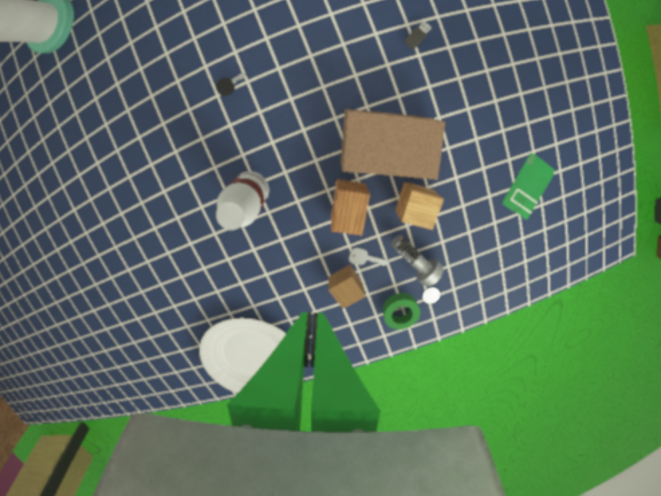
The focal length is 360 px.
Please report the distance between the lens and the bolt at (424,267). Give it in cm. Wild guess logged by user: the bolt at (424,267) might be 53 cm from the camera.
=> 47 cm.
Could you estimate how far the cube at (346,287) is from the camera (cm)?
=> 47 cm.
